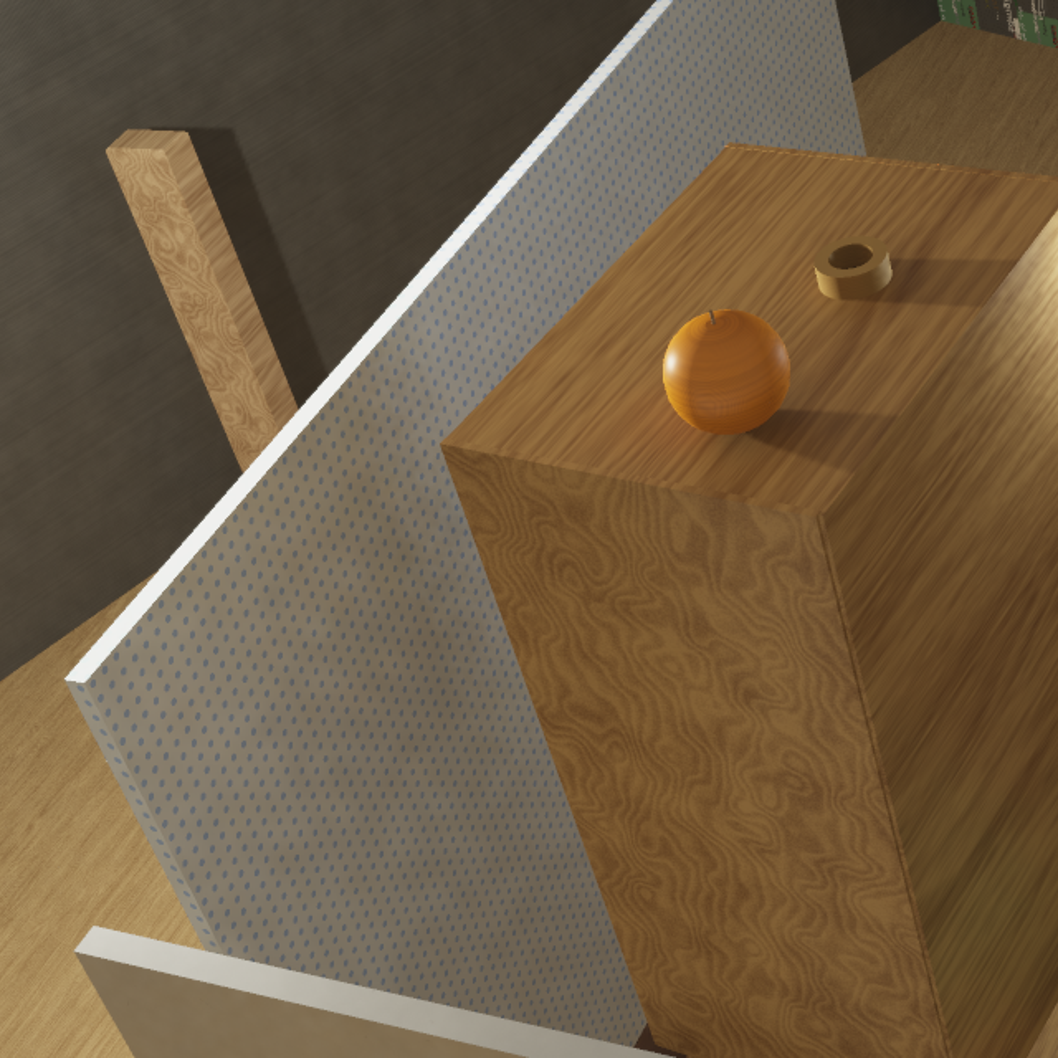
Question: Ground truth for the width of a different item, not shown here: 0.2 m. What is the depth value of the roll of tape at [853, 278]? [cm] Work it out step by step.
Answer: Physical size ≈ 5.0 cm
Edge pixels: (816, 276), (887, 260)
Size in the image = √((887 − 816)² + (276 − 260)²) = 73 px
Focal length ≈ 2370 px
Distance from the camera = focal length × physical size / size in the image = 2370 × 5.0 / 73 = 162.3 cm
